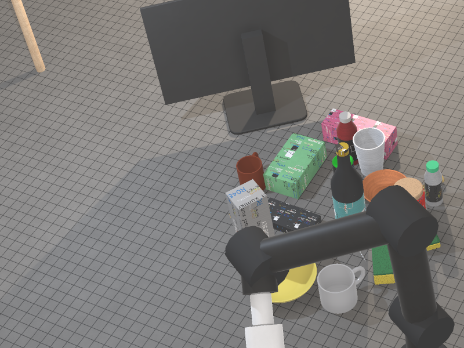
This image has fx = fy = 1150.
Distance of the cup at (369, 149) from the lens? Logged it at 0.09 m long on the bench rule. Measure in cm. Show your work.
Actual size: about 9.0 cm (as stated)
Opposite edges: (365, 127), (377, 170)
Size in pixels = sqrt((377 - 365)^2 + (170 - 127)^2) = 45 px
Depth = focal length * actual size / size in pixels = 1150 * 9.0 / 45 = 230.0 cm
